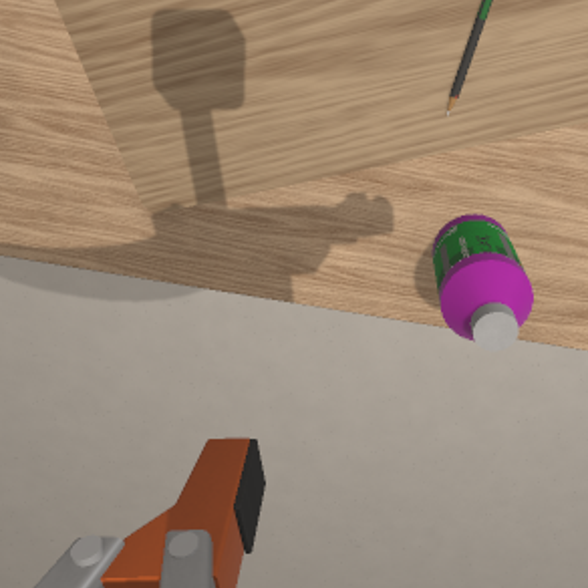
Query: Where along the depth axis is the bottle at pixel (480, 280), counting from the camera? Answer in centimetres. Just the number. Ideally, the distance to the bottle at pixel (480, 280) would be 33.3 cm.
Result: 38.7
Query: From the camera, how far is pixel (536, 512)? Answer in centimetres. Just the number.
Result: 144.2
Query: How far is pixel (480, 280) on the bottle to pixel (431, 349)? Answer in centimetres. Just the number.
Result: 90.2
